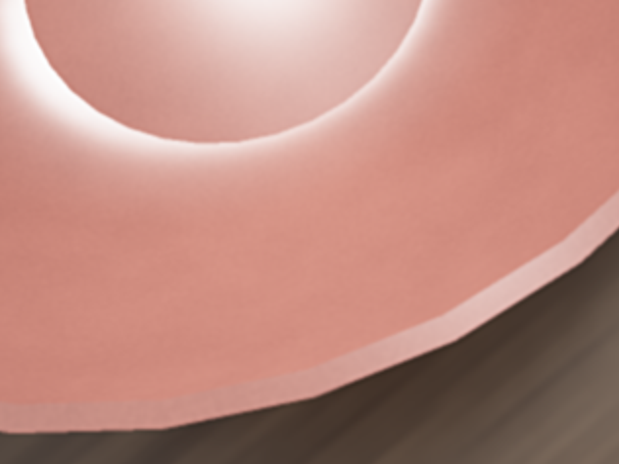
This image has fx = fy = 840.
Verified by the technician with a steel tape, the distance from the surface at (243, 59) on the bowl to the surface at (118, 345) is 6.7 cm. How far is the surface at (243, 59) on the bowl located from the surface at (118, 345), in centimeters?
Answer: 6.7 cm
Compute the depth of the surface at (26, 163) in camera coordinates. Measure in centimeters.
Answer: 15.4 cm
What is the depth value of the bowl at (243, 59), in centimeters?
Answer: 15.9 cm
